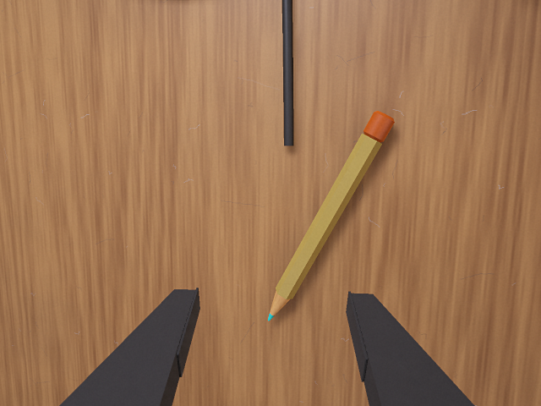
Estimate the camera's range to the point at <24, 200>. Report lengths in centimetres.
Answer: Around 21.1 cm
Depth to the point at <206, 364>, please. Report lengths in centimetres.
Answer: Around 19.3 cm
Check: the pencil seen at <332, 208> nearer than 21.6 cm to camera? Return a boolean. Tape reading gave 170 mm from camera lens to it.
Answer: True
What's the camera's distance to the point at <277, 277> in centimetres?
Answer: Around 19.1 cm
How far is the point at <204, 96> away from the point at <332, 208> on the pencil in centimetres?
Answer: Around 8.2 cm
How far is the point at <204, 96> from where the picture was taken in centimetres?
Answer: Around 18.9 cm
